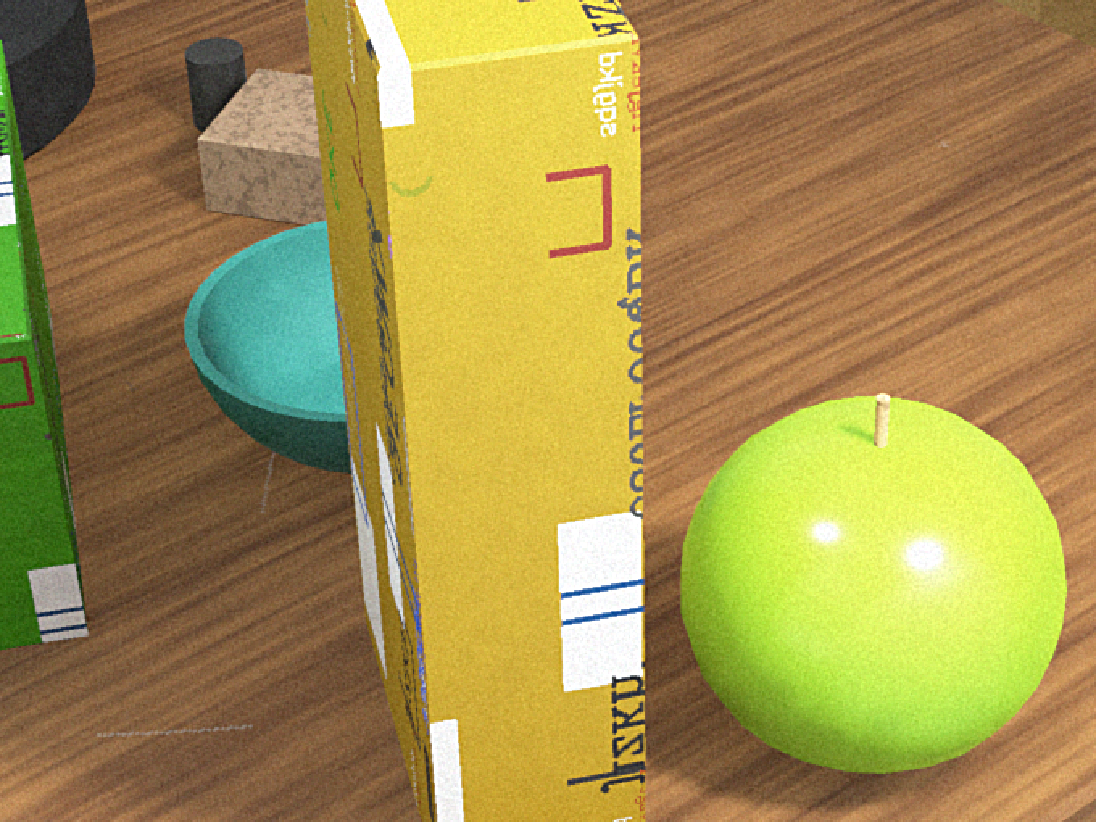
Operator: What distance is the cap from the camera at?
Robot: 676 millimeters
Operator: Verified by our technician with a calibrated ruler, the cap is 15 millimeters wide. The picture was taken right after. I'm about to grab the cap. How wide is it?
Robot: 15 millimeters
